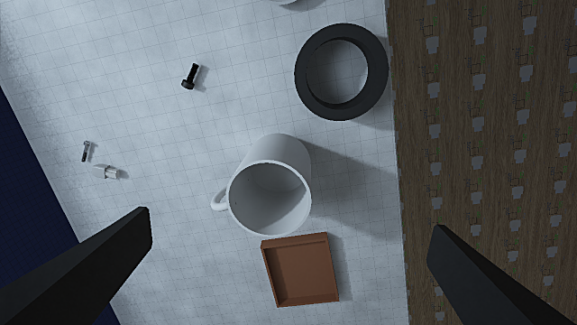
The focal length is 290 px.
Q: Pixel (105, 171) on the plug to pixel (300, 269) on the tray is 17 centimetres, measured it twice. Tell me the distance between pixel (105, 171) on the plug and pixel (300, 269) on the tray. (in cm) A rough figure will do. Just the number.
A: 17
